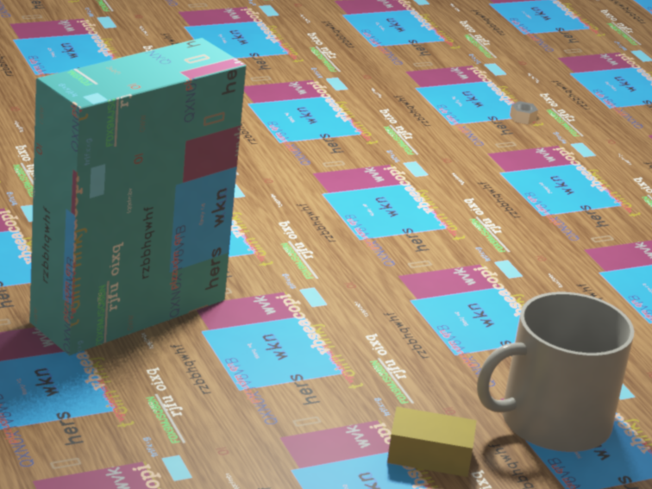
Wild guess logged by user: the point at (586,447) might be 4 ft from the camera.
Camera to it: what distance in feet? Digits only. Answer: 4.8
